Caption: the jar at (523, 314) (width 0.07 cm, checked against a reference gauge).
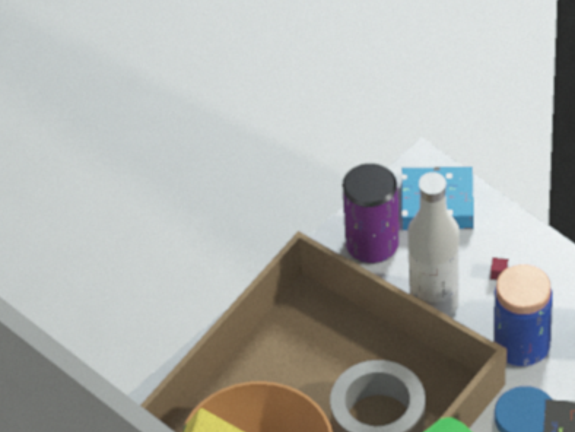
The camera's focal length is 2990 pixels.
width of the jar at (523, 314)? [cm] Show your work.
0.07 cm can't be right, so I'll go by the picture.
Depth ≈ 346.6 cm
Edge pixels: (494, 315), (550, 315)
Span in pixels = 550 - 494 = 56 px
Physical span = depth · span in pixels / focal length = 346.6 · 56 / 2990 = 6.5 cm
